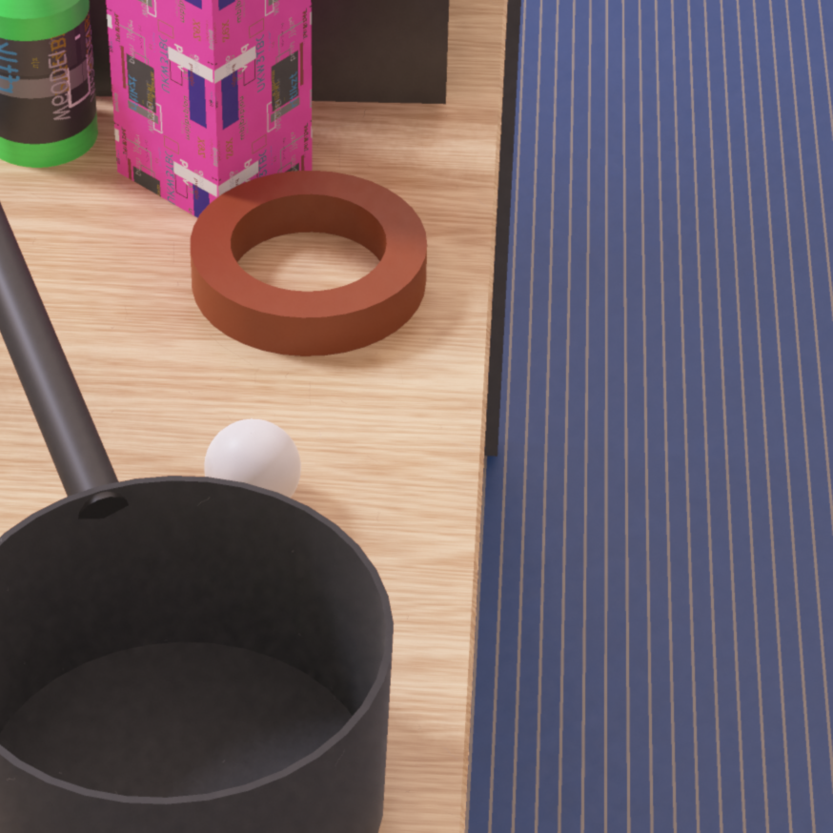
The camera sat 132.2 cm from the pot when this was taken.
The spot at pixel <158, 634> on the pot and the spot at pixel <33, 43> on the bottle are 41 cm apart.
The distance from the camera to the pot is 132.2 cm.
